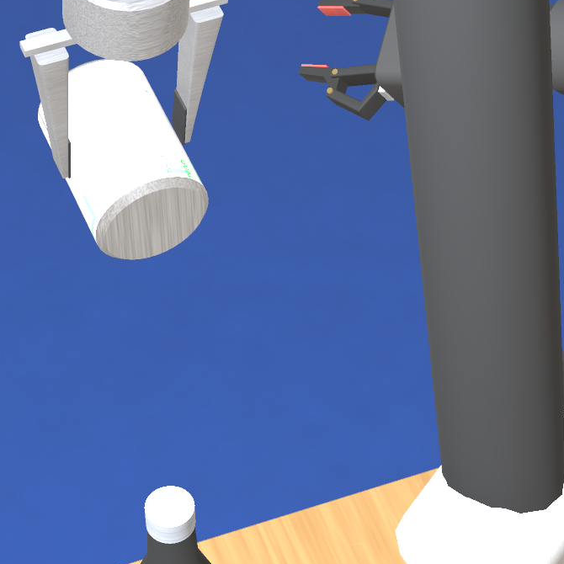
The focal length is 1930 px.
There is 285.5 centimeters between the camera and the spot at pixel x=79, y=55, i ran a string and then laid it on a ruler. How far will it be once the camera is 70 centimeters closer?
215.5 centimeters.
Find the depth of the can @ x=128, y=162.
Approximately 115.9 centimeters.
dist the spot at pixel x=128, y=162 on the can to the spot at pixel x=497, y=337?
Approximately 25.6 centimeters.
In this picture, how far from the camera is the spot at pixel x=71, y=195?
Approximately 266.6 centimeters.
